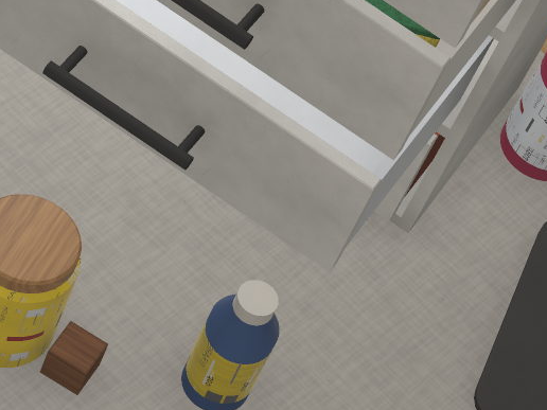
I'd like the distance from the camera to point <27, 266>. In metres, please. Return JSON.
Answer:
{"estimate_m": 1.82}
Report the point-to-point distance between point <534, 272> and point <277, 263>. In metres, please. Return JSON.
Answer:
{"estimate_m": 0.21}
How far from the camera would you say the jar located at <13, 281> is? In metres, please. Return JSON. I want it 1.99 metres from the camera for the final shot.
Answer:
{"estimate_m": 1.81}
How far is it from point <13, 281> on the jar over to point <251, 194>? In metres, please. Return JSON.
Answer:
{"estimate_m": 0.18}
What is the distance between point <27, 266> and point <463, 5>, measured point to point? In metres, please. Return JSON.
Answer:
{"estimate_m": 0.37}
